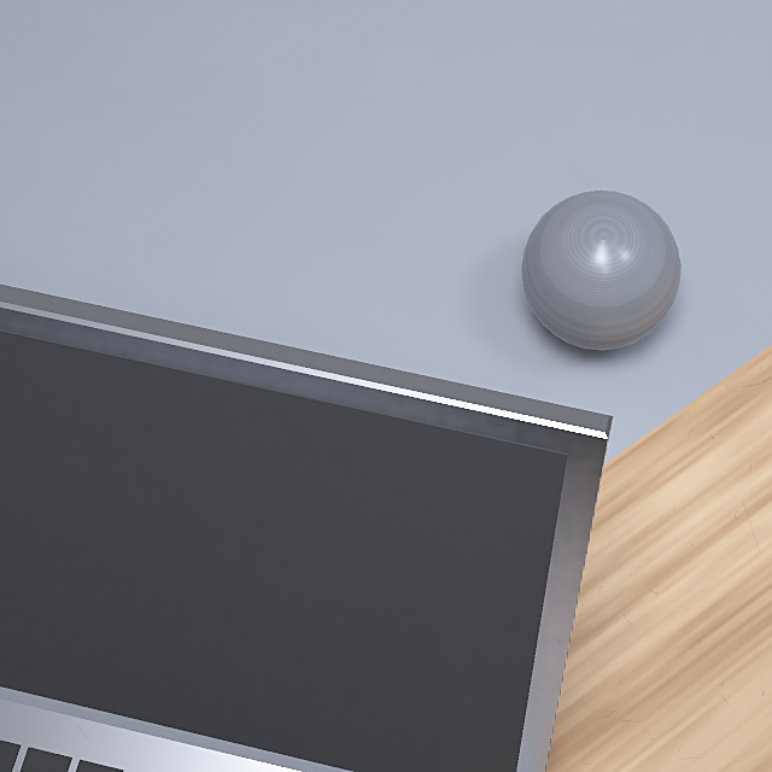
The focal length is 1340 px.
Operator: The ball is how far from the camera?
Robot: 18.9 inches.
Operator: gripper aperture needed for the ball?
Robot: 2.3 inches.
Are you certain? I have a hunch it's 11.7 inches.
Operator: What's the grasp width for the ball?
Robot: 2.3 inches.
